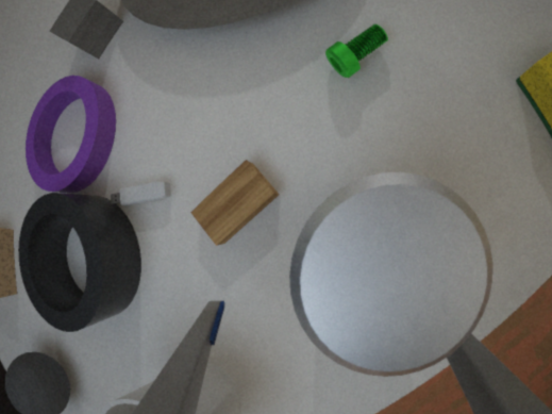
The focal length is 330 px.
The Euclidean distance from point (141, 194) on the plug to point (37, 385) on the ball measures 209 mm.
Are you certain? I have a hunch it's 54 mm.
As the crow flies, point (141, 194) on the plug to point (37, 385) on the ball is 209 mm.
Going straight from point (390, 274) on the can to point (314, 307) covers 25 mm.
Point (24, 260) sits 218 mm from the camera.
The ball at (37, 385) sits 212 mm from the camera.
